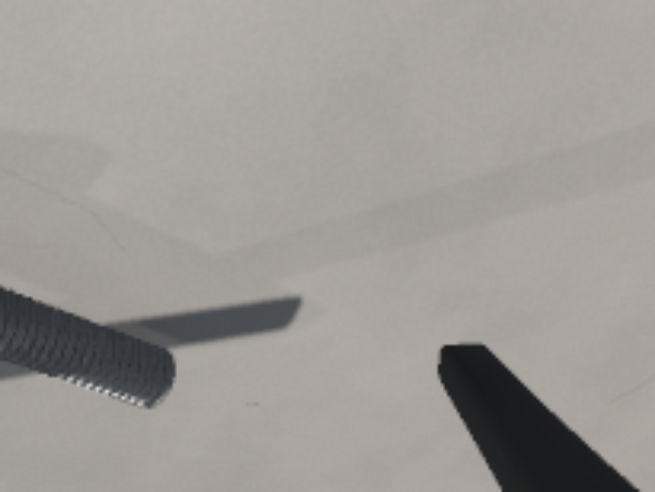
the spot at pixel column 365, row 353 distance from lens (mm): 159
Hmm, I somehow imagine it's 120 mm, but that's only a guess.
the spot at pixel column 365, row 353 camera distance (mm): 159
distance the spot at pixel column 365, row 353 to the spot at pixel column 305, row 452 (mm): 29
